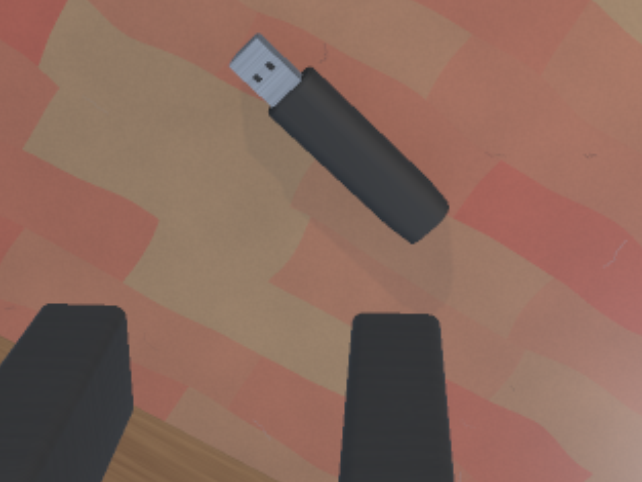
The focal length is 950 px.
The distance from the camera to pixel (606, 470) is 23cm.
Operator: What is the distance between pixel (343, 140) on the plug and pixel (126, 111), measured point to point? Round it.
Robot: Roughly 5cm
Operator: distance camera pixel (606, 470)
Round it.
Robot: 23cm
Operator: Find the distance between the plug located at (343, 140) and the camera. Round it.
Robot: Roughly 19cm
